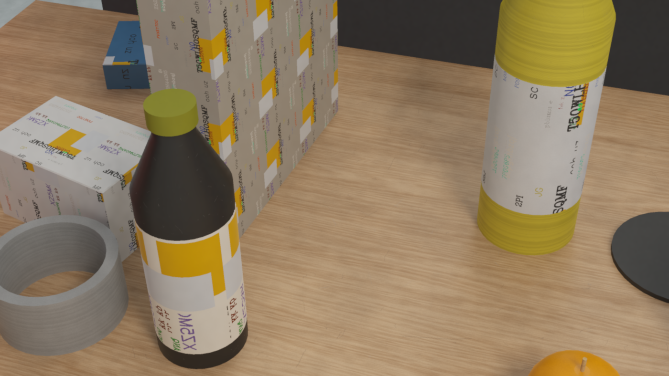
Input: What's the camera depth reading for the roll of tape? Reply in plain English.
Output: 0.611 metres, roughly.
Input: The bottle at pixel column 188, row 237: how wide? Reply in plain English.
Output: Around 0.061 metres across.
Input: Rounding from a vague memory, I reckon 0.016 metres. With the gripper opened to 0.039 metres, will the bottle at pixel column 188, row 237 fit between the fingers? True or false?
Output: false
